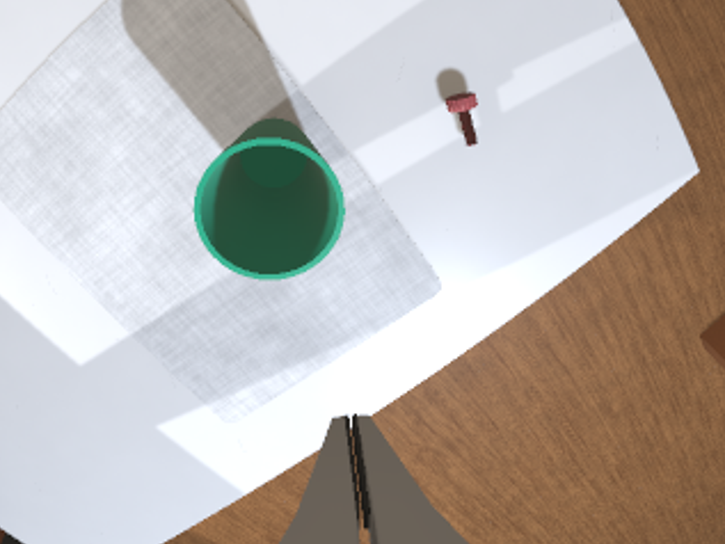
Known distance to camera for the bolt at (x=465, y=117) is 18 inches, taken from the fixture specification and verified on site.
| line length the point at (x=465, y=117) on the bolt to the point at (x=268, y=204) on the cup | 7.1 inches. |
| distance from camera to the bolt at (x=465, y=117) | 18 inches. |
